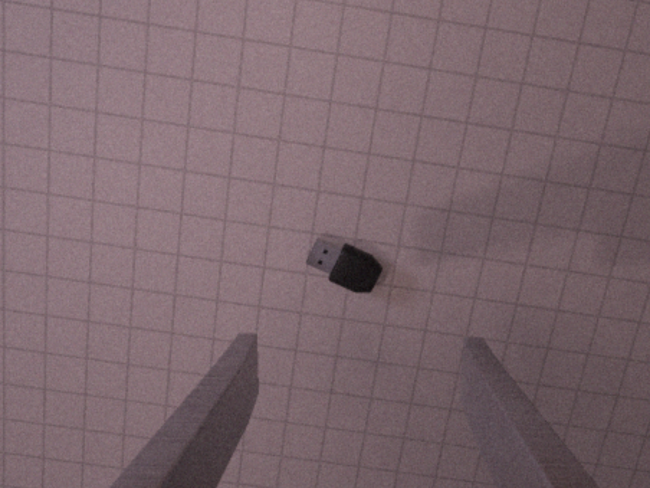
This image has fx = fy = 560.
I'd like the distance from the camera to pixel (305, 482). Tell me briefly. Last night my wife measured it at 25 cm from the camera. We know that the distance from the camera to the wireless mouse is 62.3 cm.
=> 25 cm, as you mentioned.
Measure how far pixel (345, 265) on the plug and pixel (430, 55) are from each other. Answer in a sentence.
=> It comes to 8.2 cm.
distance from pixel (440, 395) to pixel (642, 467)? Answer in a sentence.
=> I get 9.4 cm.
